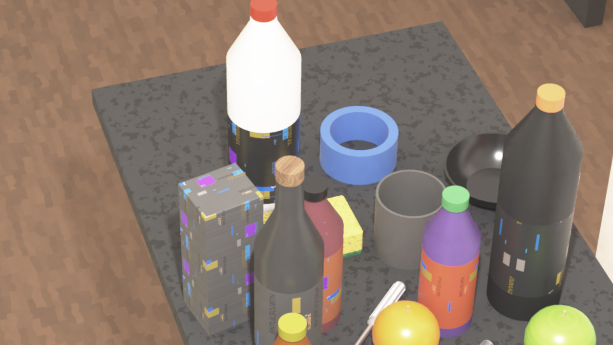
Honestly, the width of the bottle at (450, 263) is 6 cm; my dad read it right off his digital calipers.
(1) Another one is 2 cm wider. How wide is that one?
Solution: 8 cm
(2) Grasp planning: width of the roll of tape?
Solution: 9 cm
